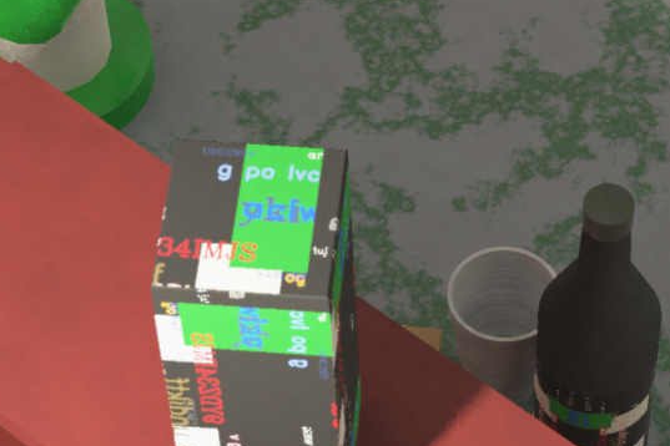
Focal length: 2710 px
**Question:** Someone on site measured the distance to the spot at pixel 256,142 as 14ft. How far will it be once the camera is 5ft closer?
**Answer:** 9ft

